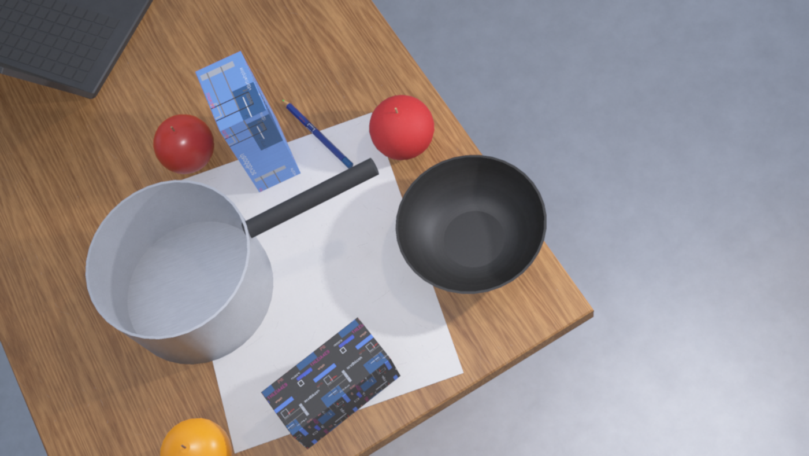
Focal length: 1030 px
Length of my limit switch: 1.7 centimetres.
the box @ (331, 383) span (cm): 13.7
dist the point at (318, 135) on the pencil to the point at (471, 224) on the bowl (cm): 24.2
